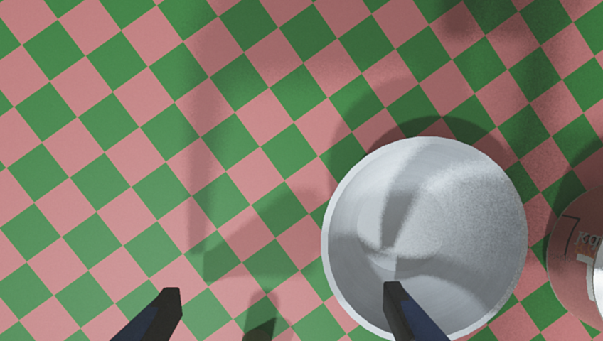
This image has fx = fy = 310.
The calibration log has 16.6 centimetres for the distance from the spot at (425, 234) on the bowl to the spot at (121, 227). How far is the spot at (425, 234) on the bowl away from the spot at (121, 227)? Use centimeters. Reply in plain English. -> I get 16.6 centimeters.
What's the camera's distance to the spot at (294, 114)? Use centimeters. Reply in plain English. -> The camera is 16.7 centimeters from the spot at (294, 114).
